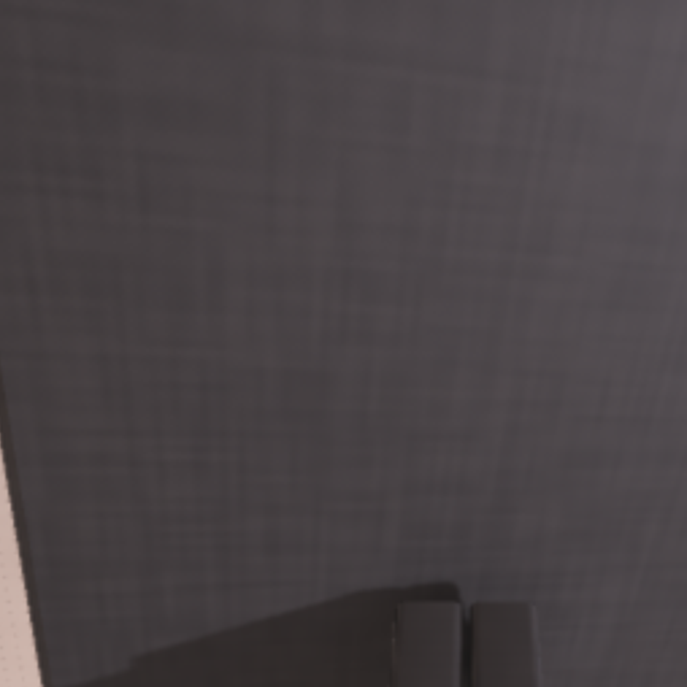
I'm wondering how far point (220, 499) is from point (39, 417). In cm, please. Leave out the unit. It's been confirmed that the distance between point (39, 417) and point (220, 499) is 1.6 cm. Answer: 1.6
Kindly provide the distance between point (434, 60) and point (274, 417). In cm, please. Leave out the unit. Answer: 3.1
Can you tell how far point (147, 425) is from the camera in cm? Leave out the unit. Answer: 7.2
